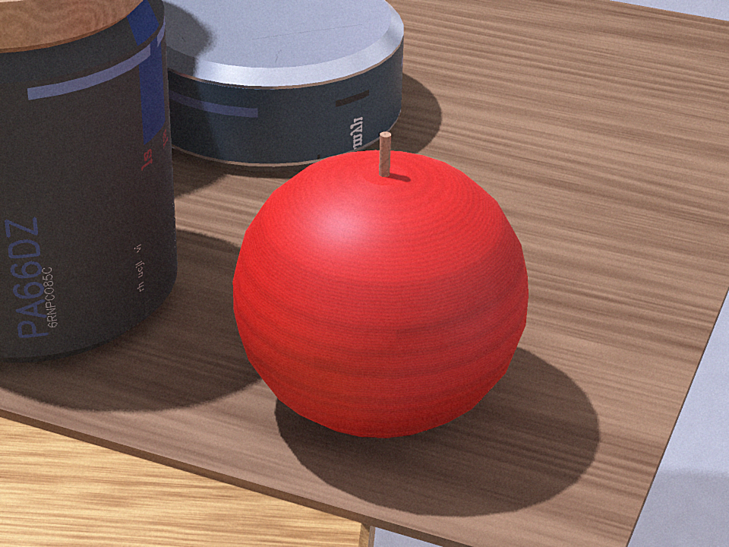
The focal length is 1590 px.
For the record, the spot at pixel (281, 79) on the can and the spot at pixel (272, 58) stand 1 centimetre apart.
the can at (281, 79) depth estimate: 48 centimetres
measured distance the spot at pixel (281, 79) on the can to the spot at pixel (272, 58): 1 centimetre
